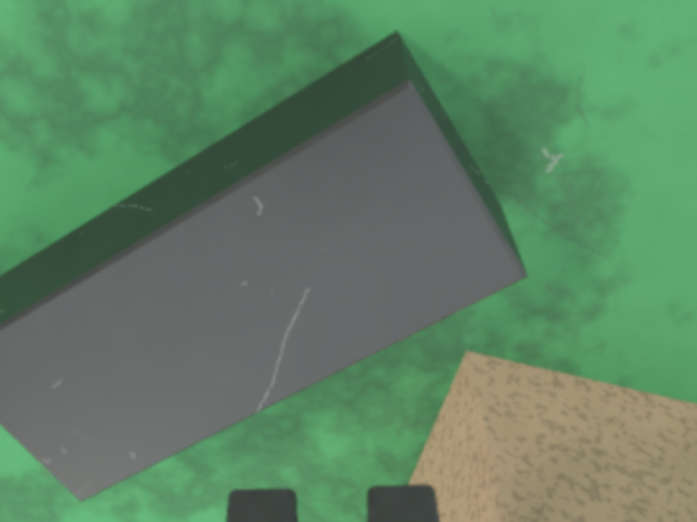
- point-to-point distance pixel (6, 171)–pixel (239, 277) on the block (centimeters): 6
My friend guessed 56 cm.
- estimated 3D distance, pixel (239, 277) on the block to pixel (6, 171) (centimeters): 6
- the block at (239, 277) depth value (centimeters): 16.4
